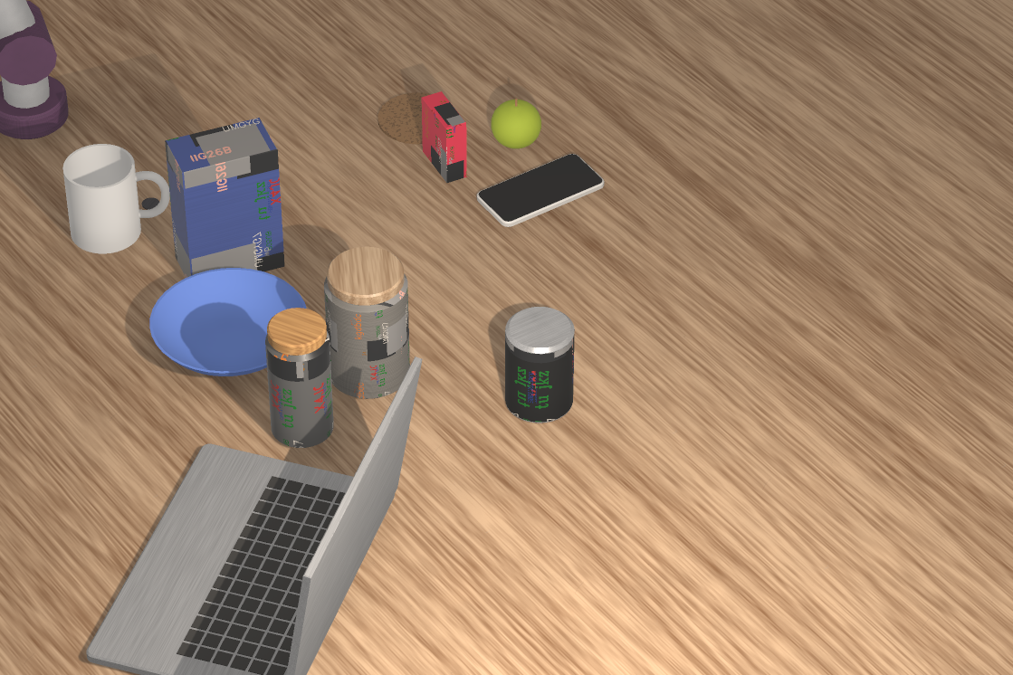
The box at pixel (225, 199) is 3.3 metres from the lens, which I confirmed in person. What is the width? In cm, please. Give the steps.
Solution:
Depth = 330.0 cm (given)
Endpoints: (170, 202), (280, 192)
Size in pixels = √((280 - 170)² + (202 - 192)²) = 110 px
Focal length ≈ 3170 px
True size = depth · size in pixels / focal length = 330.0 · 110 / 3170 = 11.5 cm
